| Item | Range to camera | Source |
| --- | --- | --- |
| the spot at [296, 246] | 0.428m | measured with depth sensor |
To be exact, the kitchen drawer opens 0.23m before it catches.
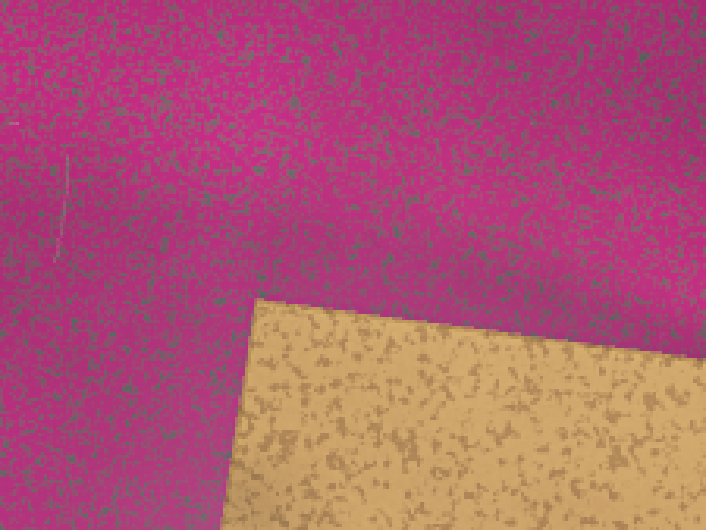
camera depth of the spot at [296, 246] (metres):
0.428
